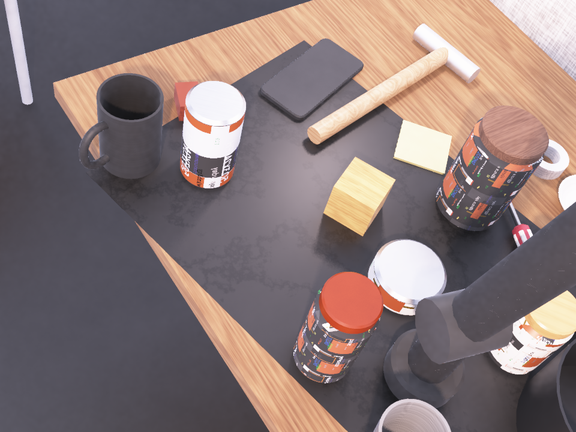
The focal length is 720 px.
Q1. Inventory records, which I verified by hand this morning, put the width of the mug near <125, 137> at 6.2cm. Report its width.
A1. 6.2cm

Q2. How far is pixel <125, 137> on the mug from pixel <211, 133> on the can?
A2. 8.2cm

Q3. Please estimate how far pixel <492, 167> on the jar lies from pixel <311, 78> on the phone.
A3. 25.6cm

